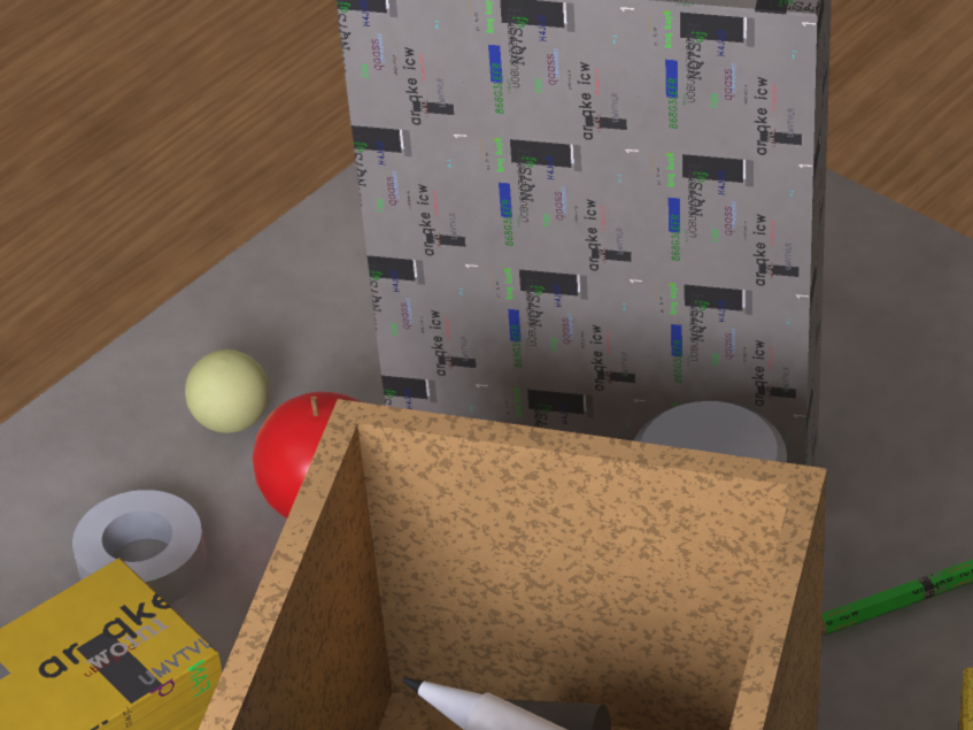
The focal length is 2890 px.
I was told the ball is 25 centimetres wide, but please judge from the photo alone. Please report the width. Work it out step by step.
Distance: about 136.8 cm
Opposite edges: (197, 362), (256, 420)
Apparent size = sqrt((256 - 197)^2 + (420 - 362)^2) = 83 px
Physical size = distance * apparent size / focal length = 136.8 * 83 / 2890 = 3.9 cm
